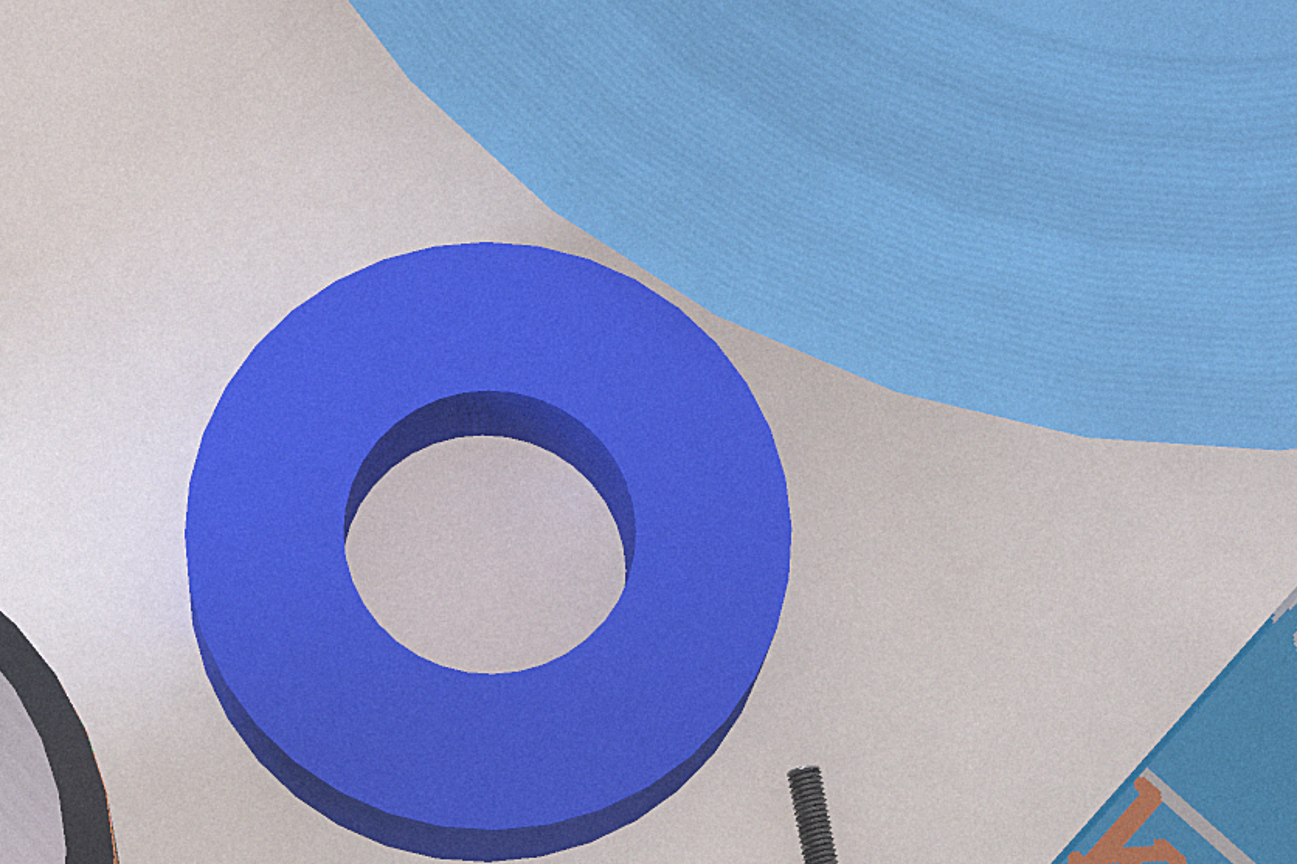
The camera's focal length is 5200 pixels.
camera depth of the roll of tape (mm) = 576
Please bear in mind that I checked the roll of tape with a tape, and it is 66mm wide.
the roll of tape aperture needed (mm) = 66
